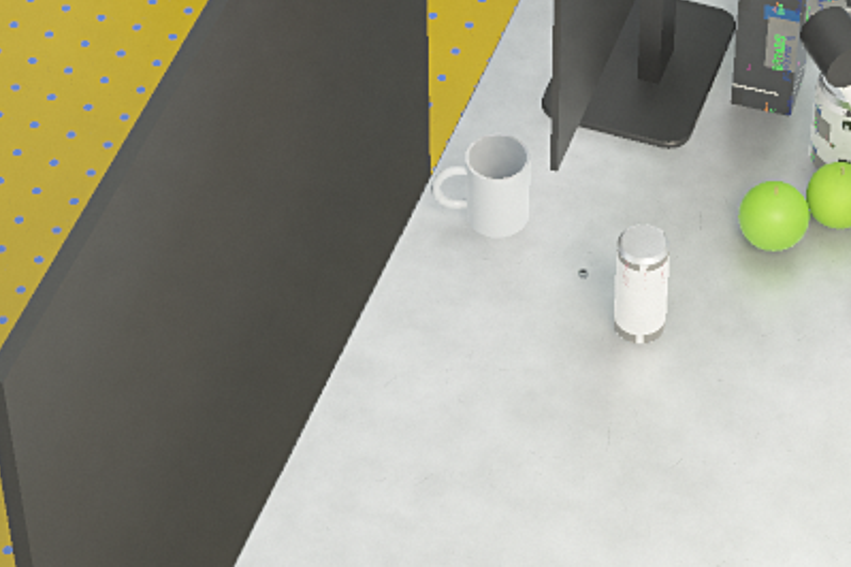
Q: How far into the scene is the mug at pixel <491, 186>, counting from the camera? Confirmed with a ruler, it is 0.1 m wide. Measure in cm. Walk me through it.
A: Actual span = 10.0 cm (your figure)
Endpoints: (431, 186), (527, 186)
Span in the image = 527 - 431 = 96 px
Focal length: about 3410 px
Depth = focal length * actual span / span in the image = 3410 * 10.0 / 96 = 355.2 cm
